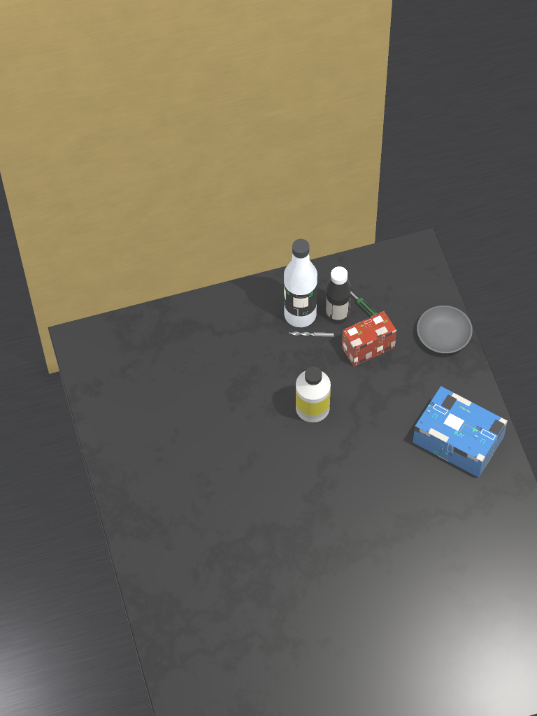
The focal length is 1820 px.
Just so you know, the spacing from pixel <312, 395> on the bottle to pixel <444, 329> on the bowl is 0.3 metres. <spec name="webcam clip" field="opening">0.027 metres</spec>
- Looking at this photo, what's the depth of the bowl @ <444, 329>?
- 3.15 metres
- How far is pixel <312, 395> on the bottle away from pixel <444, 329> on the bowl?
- 0.3 metres
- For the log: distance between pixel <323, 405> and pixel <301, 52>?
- 0.65 metres
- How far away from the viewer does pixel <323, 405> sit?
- 3.03 metres
